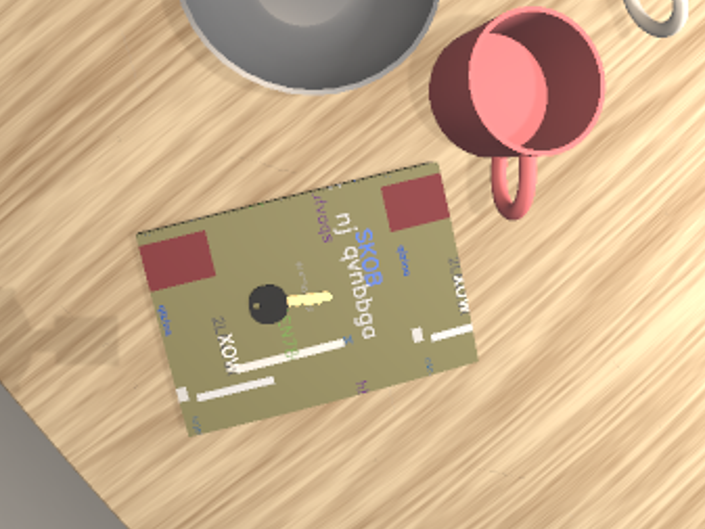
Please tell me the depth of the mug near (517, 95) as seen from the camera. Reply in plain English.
Its depth is about 19.6 inches.
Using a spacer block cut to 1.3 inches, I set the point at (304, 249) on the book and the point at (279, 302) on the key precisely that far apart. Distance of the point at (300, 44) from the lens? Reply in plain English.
The camera is 18.1 inches from the point at (300, 44).
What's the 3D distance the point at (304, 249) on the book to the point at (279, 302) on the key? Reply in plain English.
Straight line: 1.3 inches.
